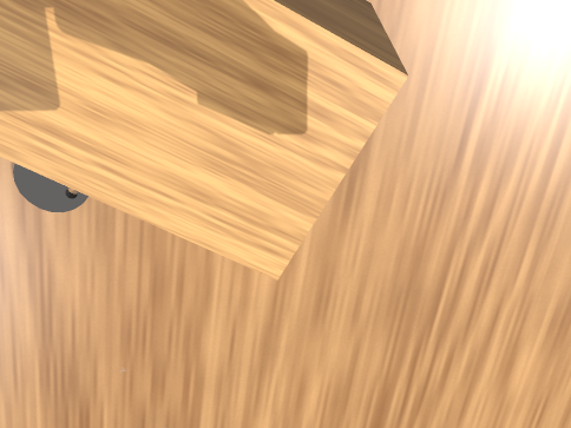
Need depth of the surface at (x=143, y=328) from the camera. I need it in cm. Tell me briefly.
Maybe 28 centimeters.
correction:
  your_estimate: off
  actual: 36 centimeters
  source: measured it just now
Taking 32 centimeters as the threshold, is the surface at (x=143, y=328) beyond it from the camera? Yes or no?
Yes
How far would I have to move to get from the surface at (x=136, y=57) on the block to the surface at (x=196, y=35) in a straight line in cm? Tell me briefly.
I get 2 centimeters.
